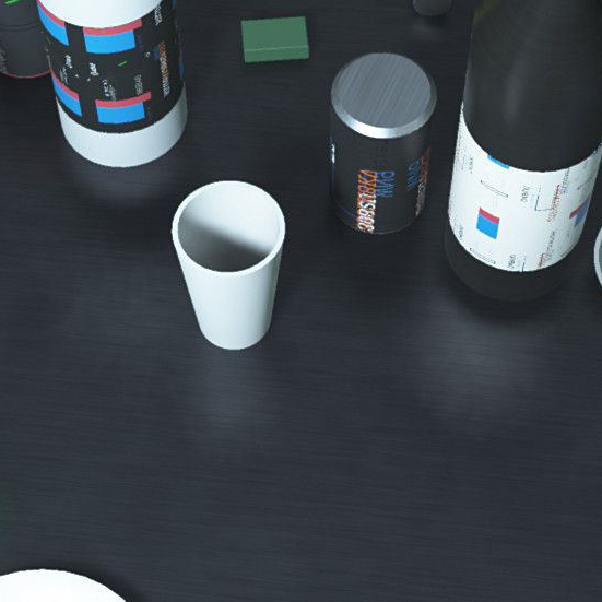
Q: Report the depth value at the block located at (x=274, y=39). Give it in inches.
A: 48.6 inches
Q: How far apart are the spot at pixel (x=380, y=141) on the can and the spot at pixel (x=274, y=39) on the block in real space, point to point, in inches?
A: 7.7 inches
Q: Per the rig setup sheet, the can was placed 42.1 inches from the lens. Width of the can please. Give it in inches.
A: 2.5 inches
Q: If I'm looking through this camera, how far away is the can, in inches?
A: 42.1 inches
